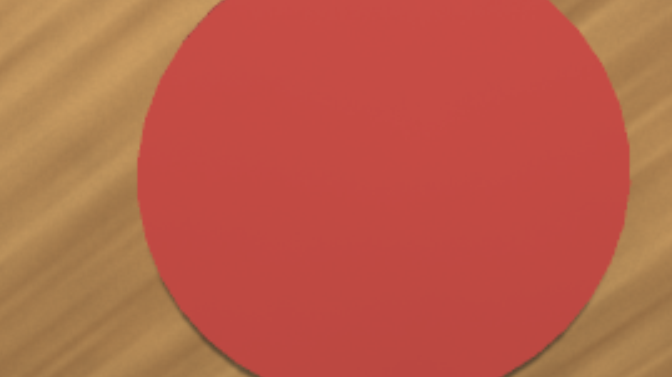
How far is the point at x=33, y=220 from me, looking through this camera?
0.225 m
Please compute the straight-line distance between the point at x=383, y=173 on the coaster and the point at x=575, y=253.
0.042 m
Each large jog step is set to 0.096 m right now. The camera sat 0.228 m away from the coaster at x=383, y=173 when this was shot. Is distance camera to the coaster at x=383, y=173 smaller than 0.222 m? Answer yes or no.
no
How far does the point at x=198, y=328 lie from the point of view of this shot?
0.24 m
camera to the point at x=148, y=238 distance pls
0.233 m
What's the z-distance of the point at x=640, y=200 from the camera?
0.234 m
